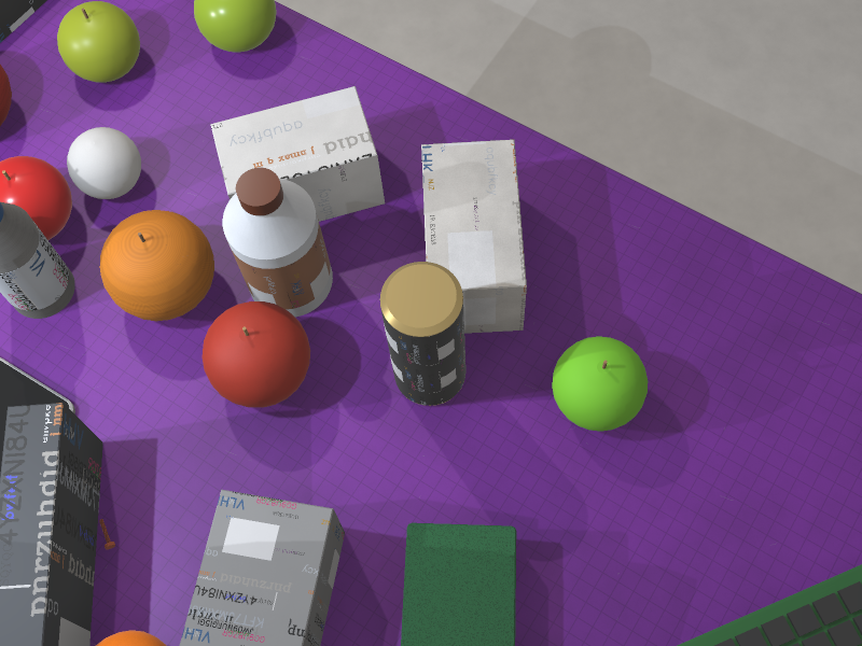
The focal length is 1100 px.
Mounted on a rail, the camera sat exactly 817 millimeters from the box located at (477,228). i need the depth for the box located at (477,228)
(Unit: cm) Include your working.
Depth ~ 81.7 cm (from the question)
Answer: 81.7 cm
